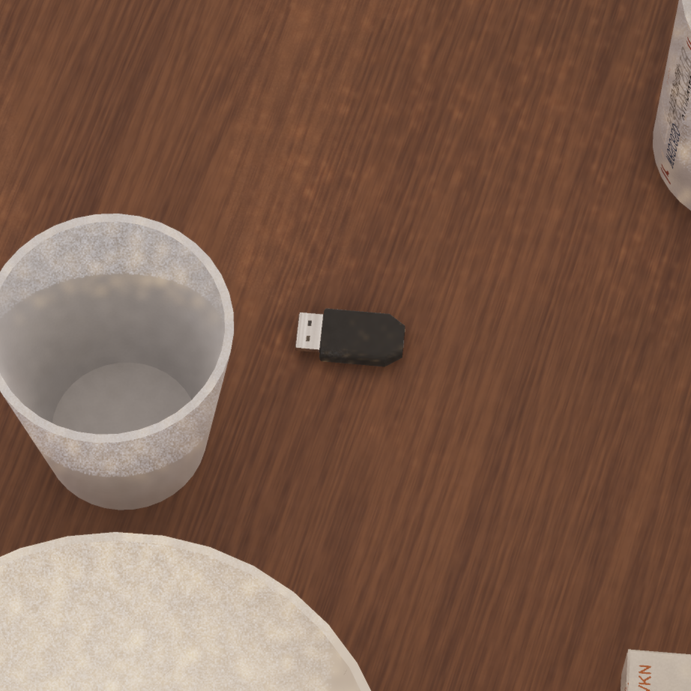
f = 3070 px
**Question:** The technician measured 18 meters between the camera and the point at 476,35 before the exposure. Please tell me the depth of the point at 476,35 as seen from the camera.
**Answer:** That 18 meters doesn't fit this picture. I'd estimate 1.169 meters.

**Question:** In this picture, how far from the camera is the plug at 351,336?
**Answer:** The depth is 1.107 meters.

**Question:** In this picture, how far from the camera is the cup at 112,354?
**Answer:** Around 1.102 meters.

